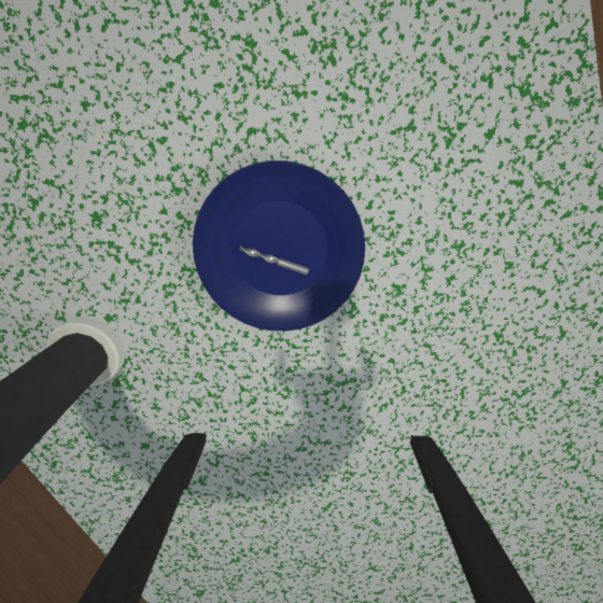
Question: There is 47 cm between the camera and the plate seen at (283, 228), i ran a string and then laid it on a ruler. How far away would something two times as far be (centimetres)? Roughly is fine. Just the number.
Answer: 94

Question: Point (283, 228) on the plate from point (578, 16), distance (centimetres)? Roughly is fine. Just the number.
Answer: 41

